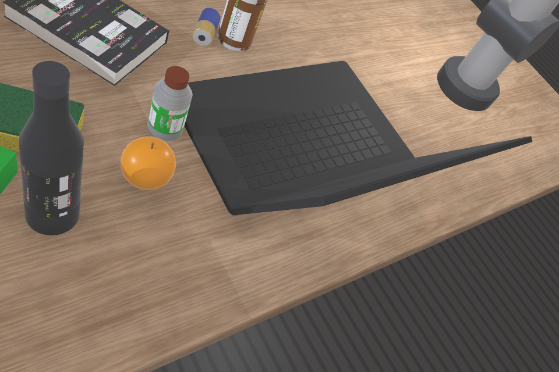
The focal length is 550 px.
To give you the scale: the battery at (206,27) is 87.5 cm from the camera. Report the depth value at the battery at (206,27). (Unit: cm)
87.5 cm from the camera.
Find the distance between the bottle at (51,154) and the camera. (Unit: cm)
That's 51.8 cm.
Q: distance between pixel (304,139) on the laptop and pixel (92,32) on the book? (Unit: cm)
Straight line: 34.7 cm.
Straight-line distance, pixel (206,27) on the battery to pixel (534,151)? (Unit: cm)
I get 63.7 cm.
